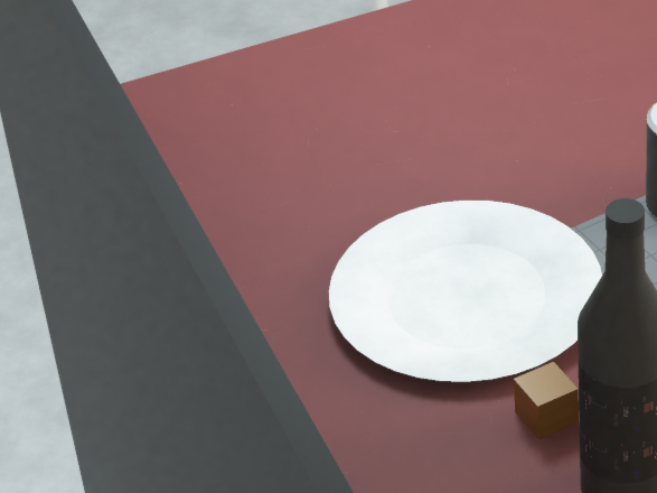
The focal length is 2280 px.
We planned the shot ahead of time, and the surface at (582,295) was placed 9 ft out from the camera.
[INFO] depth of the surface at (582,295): 9 ft
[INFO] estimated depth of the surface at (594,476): 8 ft
